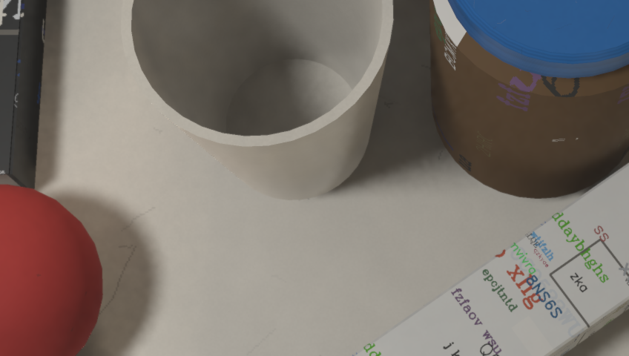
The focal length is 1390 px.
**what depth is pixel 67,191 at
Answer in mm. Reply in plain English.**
Somewhere near 495 millimeters.

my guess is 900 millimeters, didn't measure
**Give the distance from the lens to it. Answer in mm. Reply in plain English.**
It's about 495 millimeters away.

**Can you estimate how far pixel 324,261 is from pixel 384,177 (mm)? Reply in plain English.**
They're about 36 millimeters apart.

